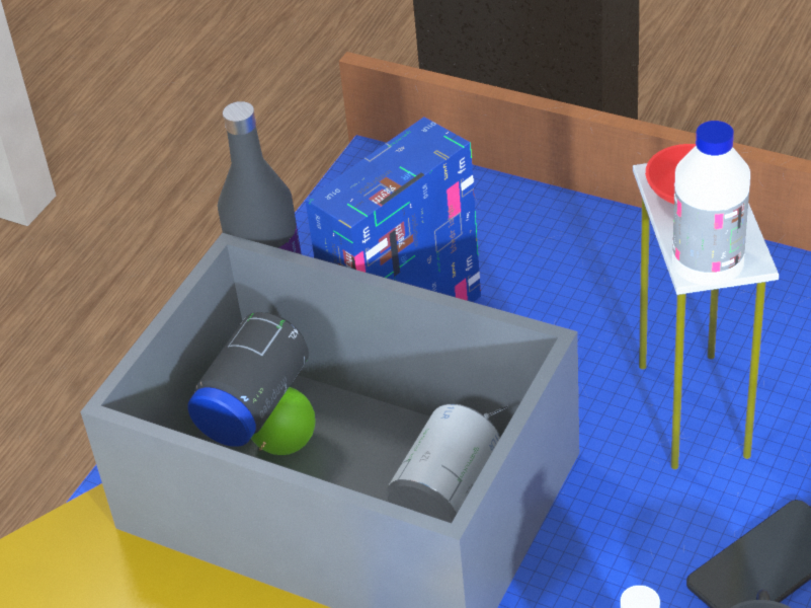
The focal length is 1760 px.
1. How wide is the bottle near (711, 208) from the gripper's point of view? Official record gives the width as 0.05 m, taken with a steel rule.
0.05 m
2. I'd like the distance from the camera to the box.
1.45 m
